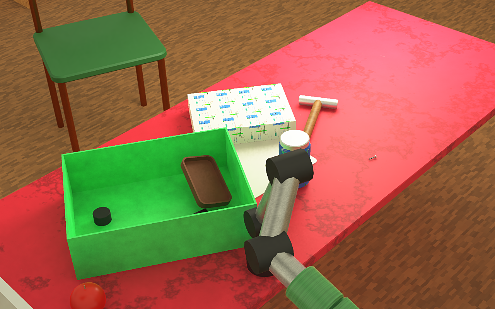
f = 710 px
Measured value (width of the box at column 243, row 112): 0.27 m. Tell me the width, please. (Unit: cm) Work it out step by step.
Physical size ≈ 27.0 cm (your figure)
So the width is 27.0 cm.
